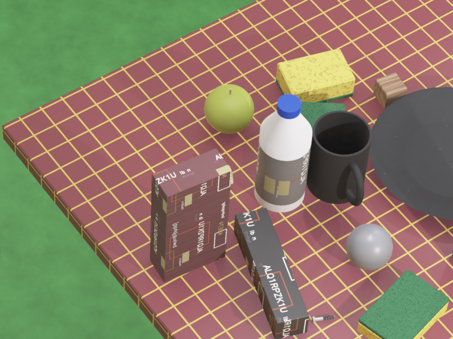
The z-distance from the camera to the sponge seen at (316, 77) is 2.49 m.
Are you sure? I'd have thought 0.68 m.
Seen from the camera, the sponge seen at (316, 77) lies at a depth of 2.49 m.
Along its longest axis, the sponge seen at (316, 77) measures 0.1 m.
